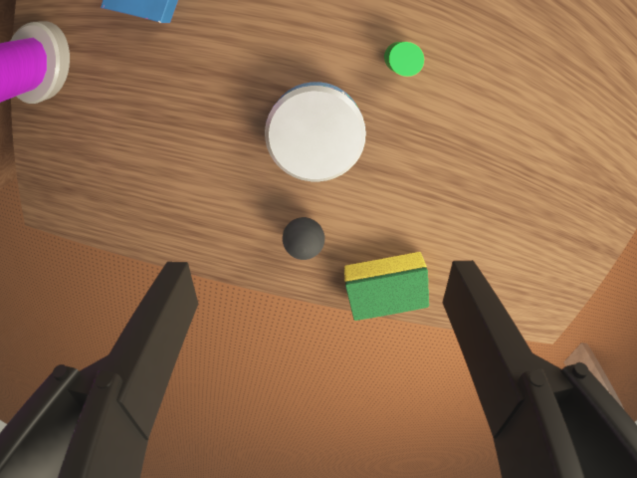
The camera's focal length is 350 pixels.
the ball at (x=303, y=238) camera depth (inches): 12.9
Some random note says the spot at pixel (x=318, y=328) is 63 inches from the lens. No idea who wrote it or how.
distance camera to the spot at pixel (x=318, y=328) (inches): 57.7
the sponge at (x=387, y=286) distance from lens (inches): 14.4
